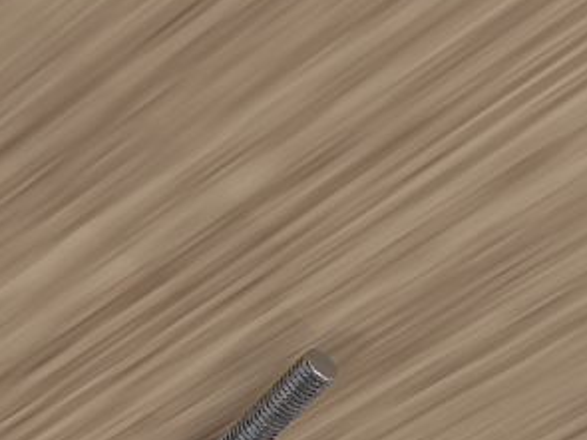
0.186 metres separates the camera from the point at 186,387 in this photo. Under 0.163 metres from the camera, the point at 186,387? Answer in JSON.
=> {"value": false}
